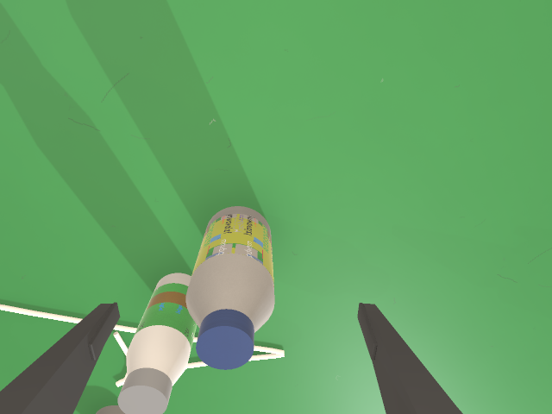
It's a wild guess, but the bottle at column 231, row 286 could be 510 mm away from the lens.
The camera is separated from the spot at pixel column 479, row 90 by 260 mm.
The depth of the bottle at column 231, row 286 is 201 mm.
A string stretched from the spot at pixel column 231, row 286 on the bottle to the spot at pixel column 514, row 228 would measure 255 mm.
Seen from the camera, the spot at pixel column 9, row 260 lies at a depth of 300 mm.
